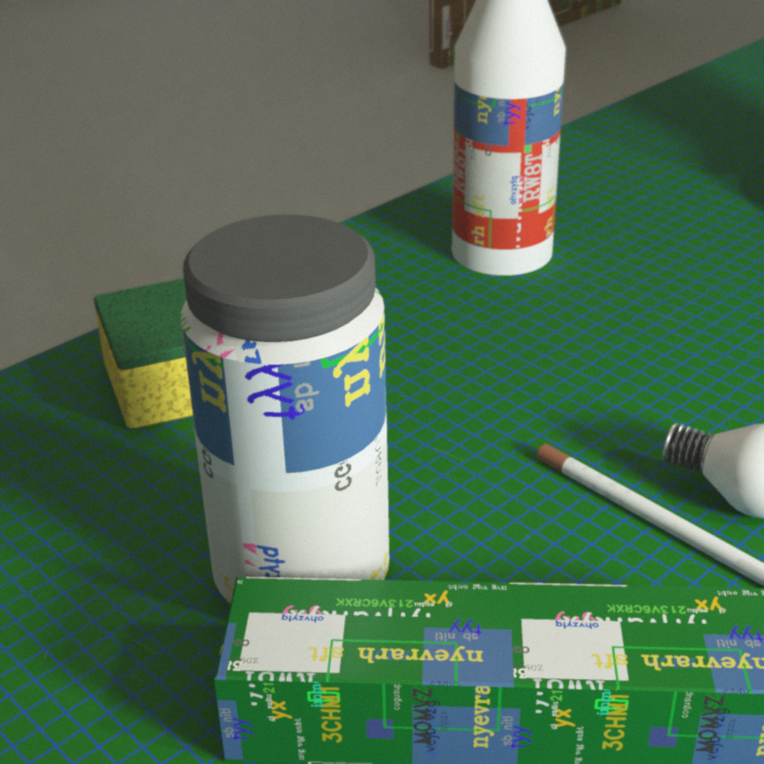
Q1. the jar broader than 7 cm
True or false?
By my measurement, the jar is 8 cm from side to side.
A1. true

